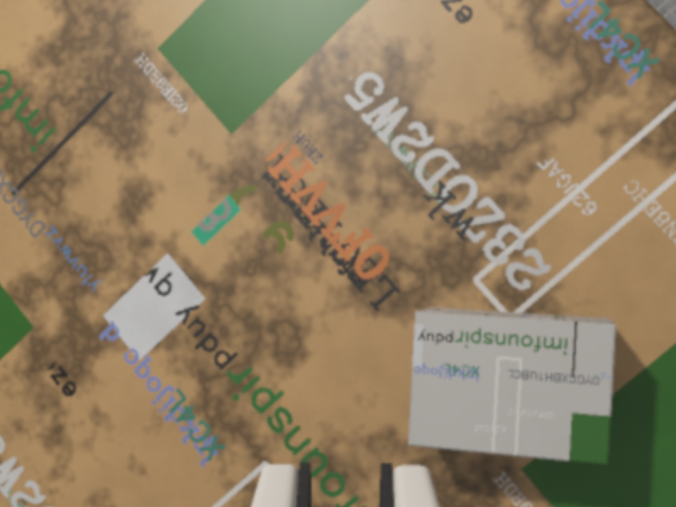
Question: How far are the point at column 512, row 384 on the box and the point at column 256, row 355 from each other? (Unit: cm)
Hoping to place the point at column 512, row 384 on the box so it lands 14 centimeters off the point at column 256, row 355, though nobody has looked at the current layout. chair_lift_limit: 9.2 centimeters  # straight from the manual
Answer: 14.1

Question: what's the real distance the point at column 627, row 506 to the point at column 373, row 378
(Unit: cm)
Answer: 13.3

